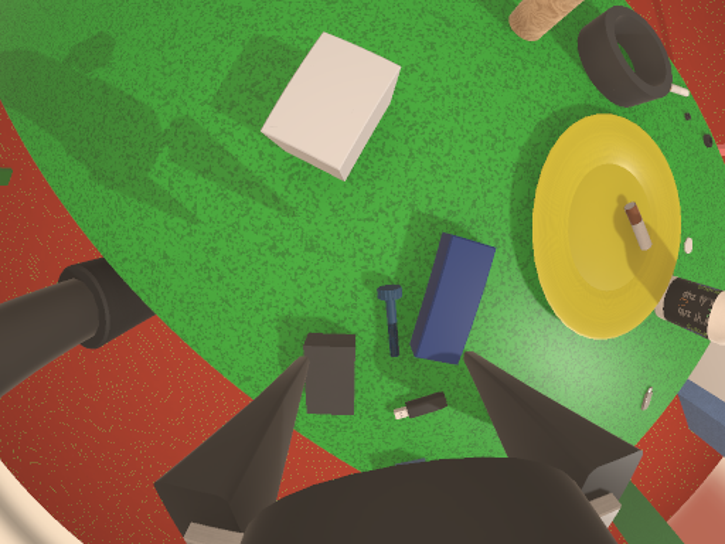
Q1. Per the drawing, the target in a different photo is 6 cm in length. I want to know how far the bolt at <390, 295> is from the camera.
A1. ~24 cm.

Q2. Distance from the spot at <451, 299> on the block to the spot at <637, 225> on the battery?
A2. ~21.3 cm.

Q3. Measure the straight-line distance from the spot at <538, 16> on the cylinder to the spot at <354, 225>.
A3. ~23.7 cm.

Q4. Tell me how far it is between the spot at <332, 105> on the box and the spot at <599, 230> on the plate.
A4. ~25.9 cm.

